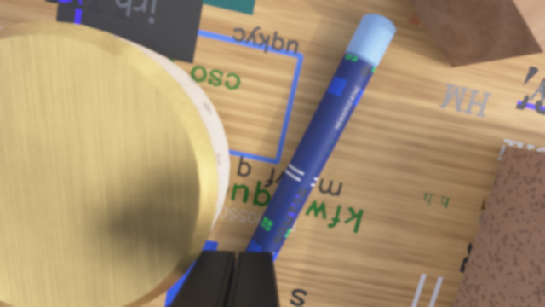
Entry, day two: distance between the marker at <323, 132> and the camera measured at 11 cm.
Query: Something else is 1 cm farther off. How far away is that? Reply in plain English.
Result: It works out to 12 cm.
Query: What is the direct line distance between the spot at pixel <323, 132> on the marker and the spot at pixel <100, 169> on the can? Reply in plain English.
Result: 7 cm
